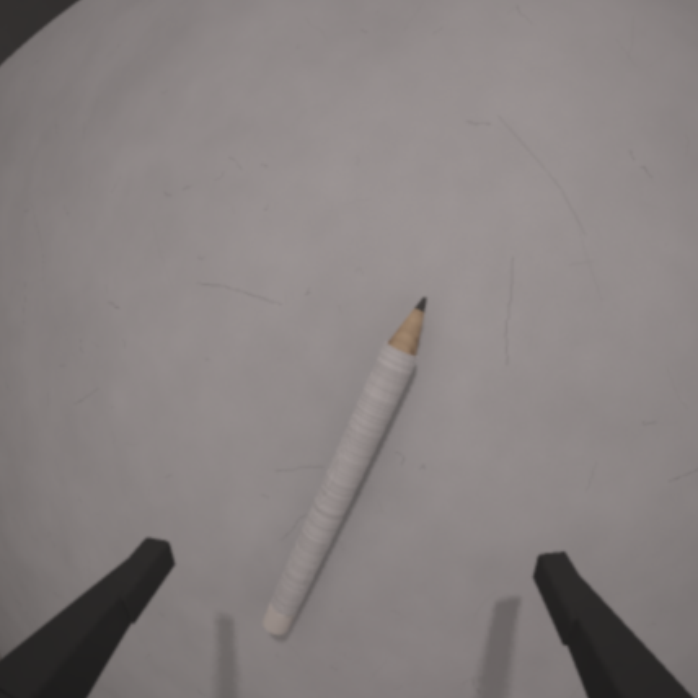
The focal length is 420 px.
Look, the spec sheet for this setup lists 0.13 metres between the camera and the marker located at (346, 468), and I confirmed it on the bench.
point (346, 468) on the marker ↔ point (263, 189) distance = 0.11 metres
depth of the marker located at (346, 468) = 0.13 metres
